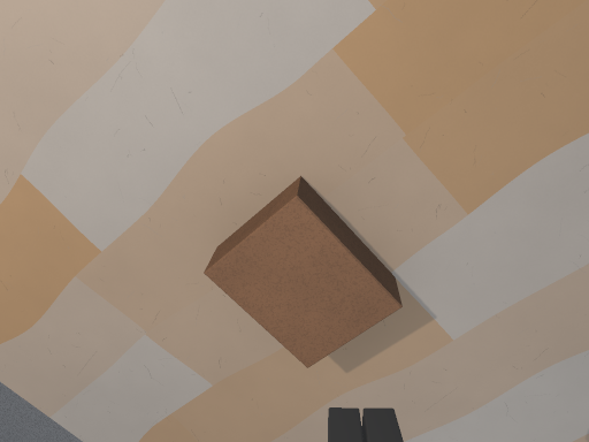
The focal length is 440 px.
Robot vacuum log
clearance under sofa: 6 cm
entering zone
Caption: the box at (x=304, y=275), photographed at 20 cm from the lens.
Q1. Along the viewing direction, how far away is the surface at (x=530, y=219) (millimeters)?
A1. Relative to the camera, the surface at (x=530, y=219) sits at a depth of 210 mm.

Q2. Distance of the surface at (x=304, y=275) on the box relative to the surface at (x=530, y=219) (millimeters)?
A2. The segment joining the surface at (x=304, y=275) on the box and the surface at (x=530, y=219) has a length of 113 mm.

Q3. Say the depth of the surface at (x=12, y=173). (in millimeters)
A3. Seen from the camera, the surface at (x=12, y=173) lies at a depth of 221 mm.

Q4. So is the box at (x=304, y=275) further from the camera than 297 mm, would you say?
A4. No

